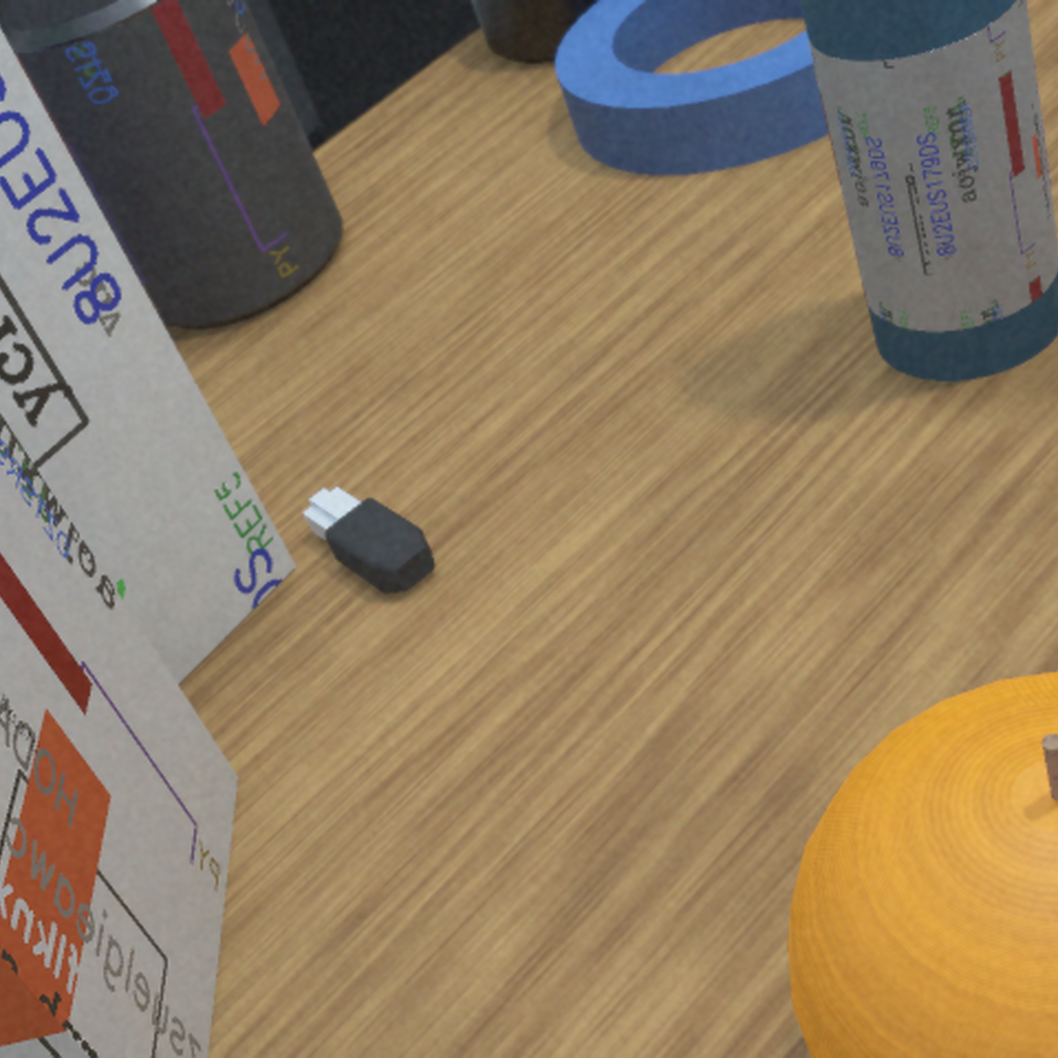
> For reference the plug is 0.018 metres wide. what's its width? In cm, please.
1.8 centimetres.
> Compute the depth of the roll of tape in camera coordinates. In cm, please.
49.1 centimetres.
